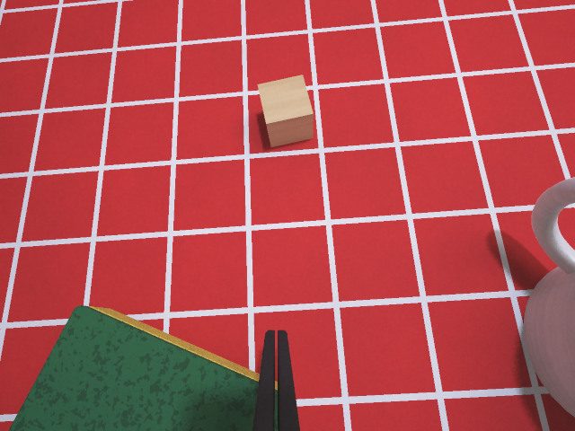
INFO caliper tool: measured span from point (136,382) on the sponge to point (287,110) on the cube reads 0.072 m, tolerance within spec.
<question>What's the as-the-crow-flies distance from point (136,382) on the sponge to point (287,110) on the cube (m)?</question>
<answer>0.072 m.</answer>
